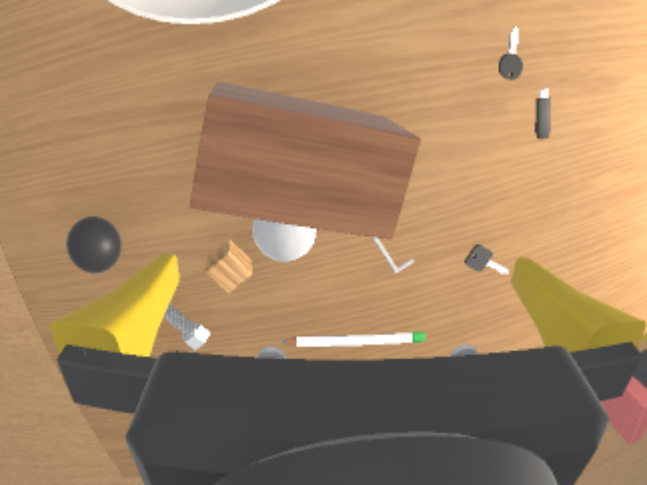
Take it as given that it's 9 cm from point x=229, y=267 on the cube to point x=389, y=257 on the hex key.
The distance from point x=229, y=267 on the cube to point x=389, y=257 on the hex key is 9 cm.
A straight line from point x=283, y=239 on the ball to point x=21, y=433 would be 144 cm long.
